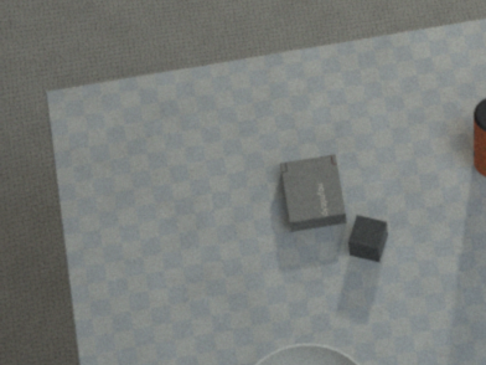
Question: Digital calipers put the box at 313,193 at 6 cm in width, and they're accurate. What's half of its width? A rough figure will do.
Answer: Going by the figure you gave, it's 3 cm.

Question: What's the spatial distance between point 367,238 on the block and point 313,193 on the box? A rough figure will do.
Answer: The vector from point 367,238 on the block to point 313,193 on the box has a length of 9 cm.

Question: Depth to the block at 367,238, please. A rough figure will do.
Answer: Relative to the camera, the block at 367,238 sits at a depth of 244 cm.

